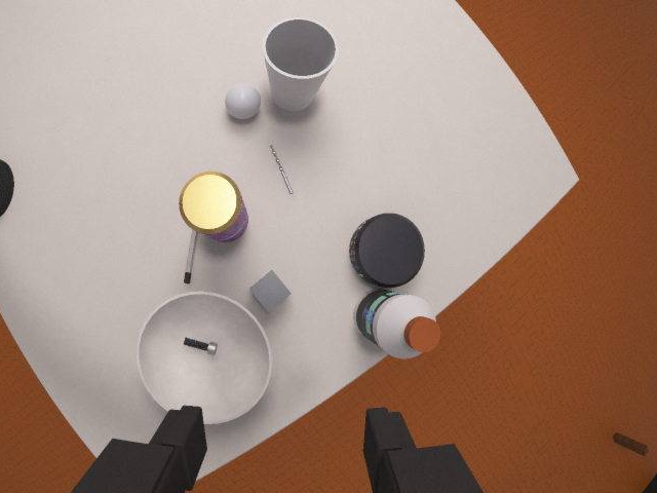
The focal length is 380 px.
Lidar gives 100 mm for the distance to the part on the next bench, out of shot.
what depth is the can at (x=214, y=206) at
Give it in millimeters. 295 mm.
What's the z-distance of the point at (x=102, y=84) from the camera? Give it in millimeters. 405 mm.
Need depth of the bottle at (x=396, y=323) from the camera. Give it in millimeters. 335 mm.
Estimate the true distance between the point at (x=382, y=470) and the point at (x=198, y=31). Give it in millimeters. 521 mm.
